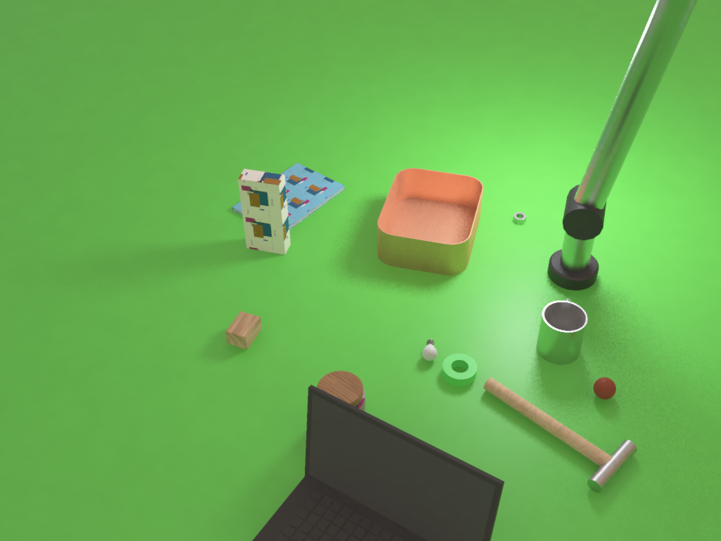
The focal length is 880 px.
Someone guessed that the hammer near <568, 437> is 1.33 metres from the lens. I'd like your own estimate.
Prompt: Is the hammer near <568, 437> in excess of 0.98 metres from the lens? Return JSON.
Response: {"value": true}

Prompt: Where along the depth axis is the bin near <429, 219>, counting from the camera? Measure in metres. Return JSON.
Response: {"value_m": 1.97}

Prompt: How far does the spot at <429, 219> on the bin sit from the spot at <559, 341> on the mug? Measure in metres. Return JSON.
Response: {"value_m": 0.48}

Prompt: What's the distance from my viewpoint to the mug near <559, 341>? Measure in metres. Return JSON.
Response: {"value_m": 1.6}

